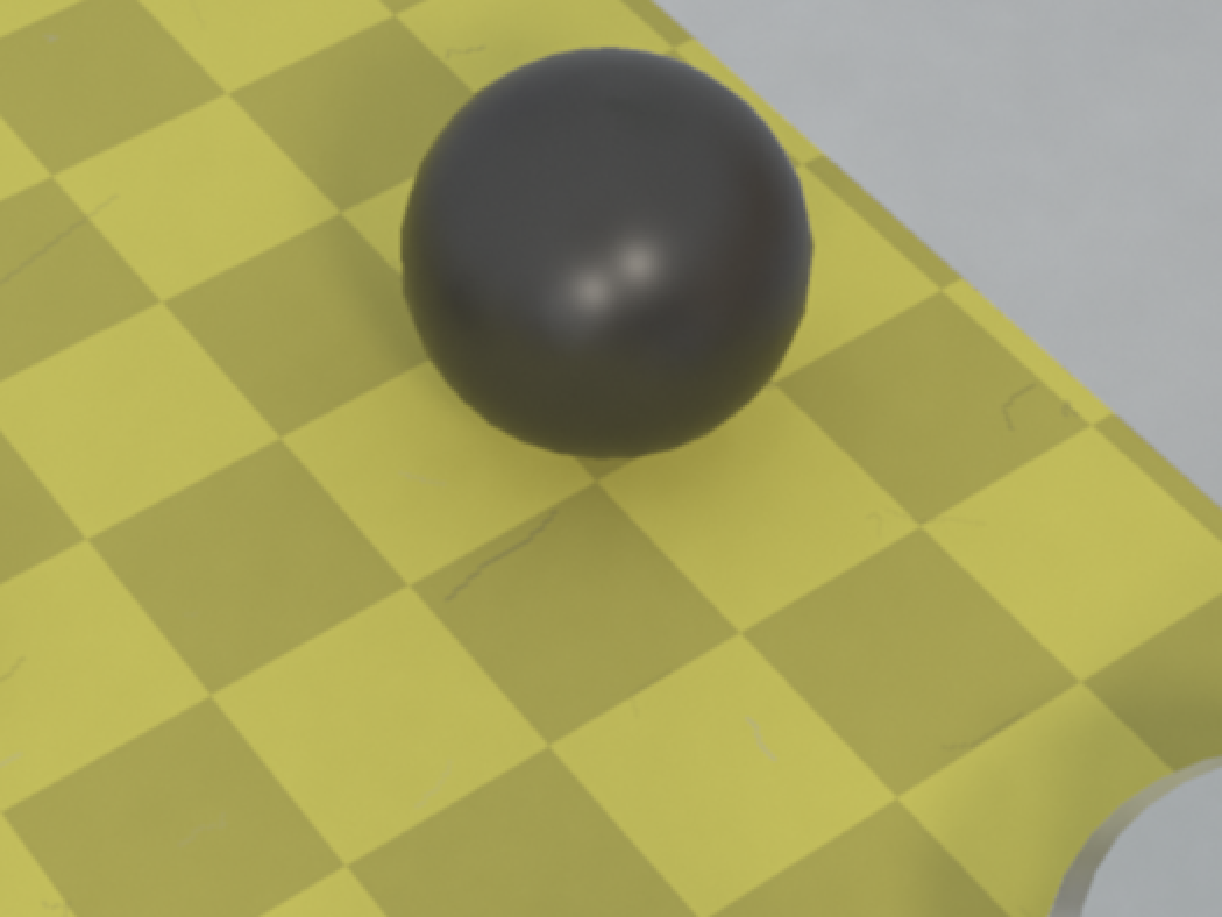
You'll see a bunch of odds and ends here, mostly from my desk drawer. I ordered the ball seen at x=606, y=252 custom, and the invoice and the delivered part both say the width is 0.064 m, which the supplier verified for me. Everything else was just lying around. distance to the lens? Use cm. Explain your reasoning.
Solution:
Real span = 6.4 cm (your figure)
Opposite edges: (401, 252), (811, 252)
Span in pixels = 811 - 401 = 410 px
Focal length ~ 3270 px
Depth = focal length * real span / span in pixels = 3270 * 6.4 / 410 = 51.0 cm
